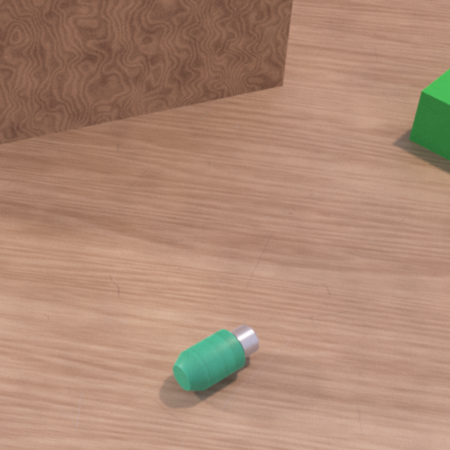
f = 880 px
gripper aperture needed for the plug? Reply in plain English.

The width across the plug works out to 0.8 inches.

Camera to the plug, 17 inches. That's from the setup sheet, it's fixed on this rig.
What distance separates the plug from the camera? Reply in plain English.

Measured from the camera, the plug is 17 inches away.

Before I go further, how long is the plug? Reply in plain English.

The overall length of the plug works out to 1.9 inches.

